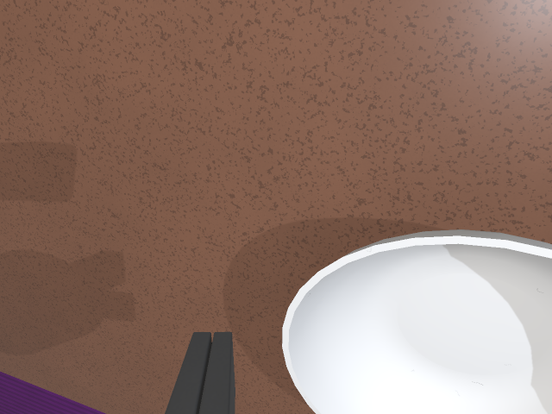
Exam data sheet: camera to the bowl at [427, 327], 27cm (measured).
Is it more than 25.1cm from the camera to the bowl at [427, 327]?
Yes.
